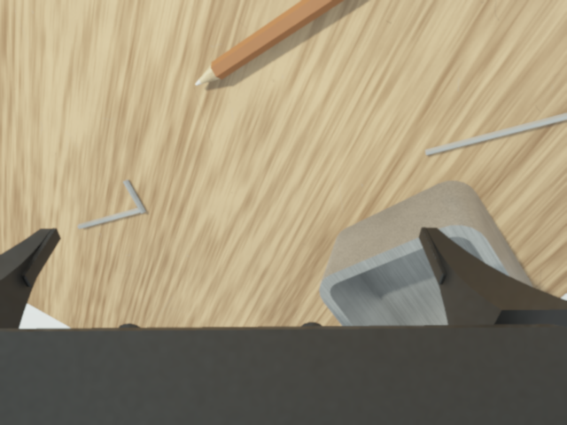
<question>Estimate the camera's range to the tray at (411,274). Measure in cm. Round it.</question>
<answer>26</answer>
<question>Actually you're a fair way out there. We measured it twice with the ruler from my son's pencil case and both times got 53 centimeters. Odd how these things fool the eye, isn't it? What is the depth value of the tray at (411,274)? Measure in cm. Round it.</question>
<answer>53</answer>
